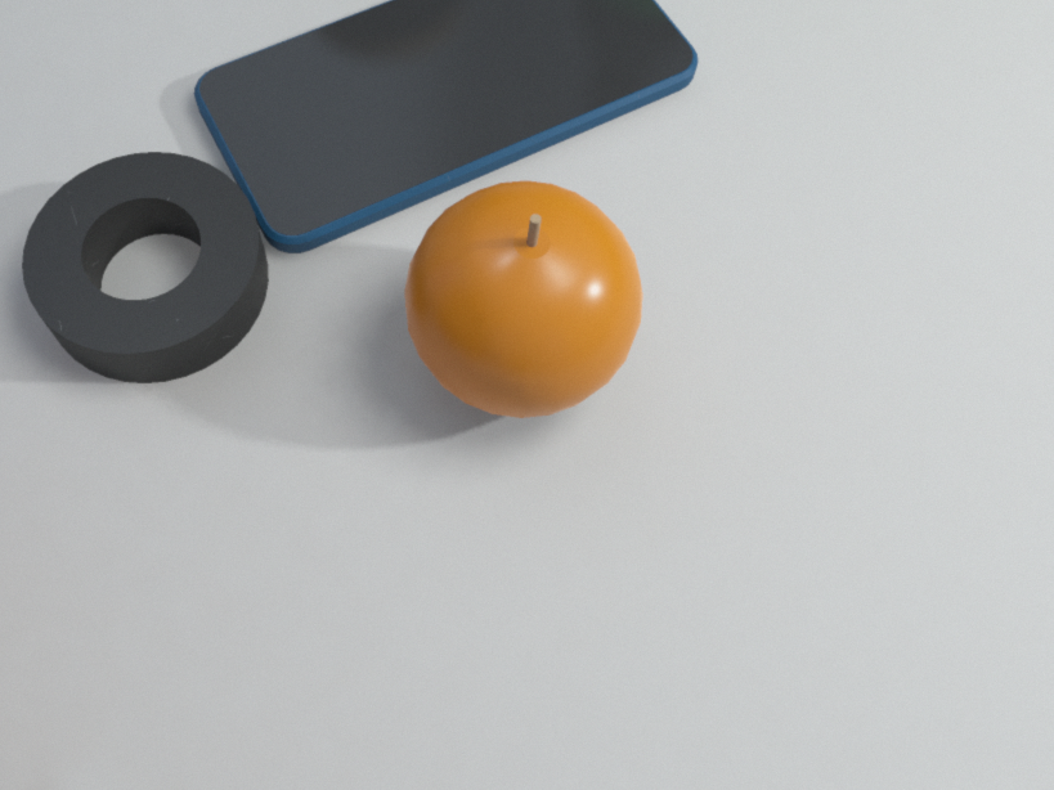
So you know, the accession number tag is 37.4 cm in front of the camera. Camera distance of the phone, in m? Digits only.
0.318
